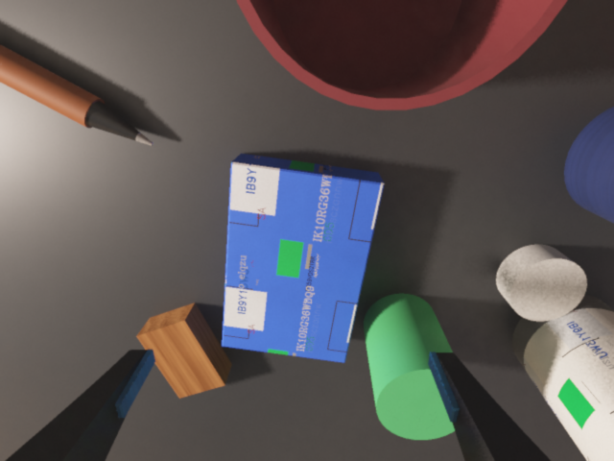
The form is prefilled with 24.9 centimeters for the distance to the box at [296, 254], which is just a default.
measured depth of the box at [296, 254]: 19.2 centimeters.
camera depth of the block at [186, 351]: 22.6 centimeters.
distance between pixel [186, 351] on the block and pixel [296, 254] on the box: 9.9 centimeters.
